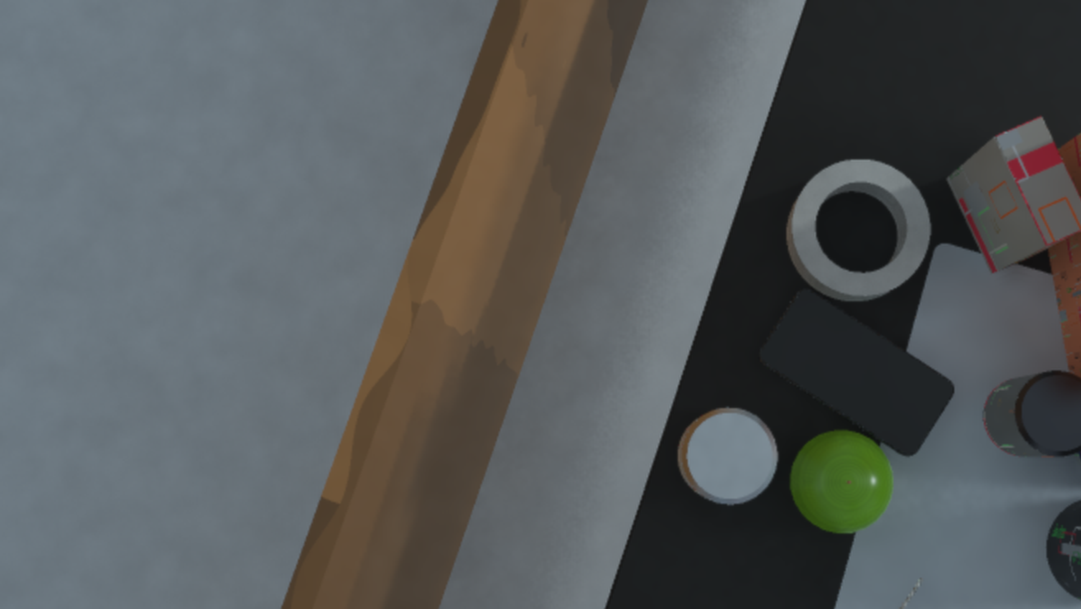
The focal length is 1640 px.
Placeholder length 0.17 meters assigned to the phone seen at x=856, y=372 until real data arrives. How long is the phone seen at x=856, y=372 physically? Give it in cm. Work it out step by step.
Depth ≈ 137.2 cm
Endpoints: (779, 322), (935, 423)
Size in the image = √((935 - 779)² + (423 - 322)²) = 186 px
Real size = depth · size in the image / focal length = 137.2 · 186 / 1640 = 15.6 cm
